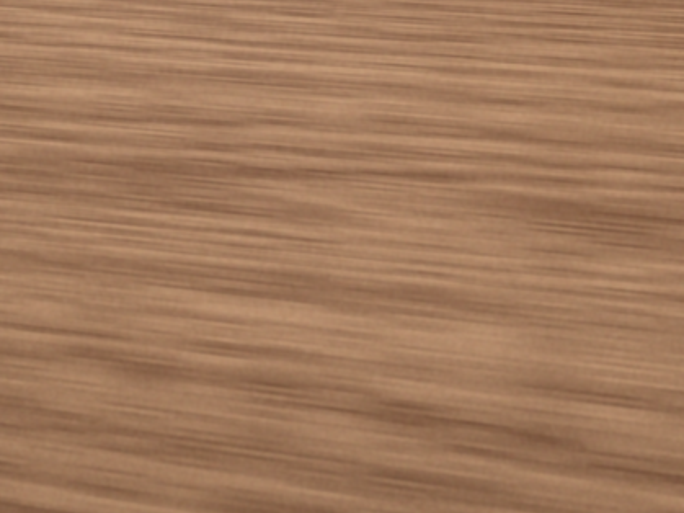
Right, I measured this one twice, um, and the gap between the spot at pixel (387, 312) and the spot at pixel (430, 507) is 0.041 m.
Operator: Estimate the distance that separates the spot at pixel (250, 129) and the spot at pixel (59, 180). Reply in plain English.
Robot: 0.048 m
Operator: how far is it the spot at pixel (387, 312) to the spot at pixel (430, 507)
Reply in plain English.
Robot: From what you told me, 0.041 m.
